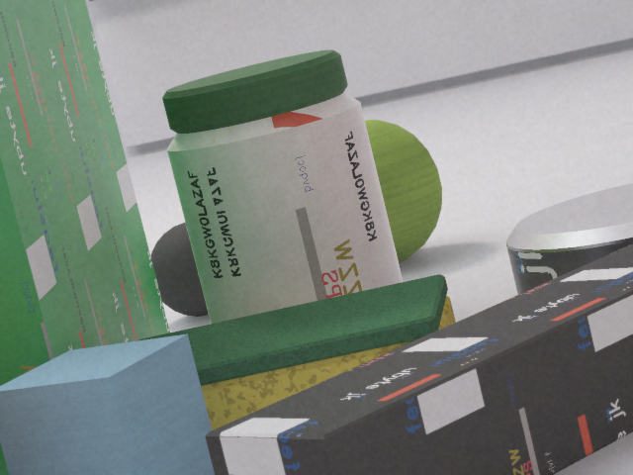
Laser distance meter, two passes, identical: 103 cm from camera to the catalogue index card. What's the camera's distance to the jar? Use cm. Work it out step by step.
Actual size: about 6.9 cm
Edges: (182, 208), (374, 162)
Apparent size = sqrt((374 - 182)^2 + (208 - 162)^2) = 197 px
Focal length: about 2130 px
Distance from the camera = focal length * actual size / apparent size = 2130 * 6.9 / 197 = 74.6 cm
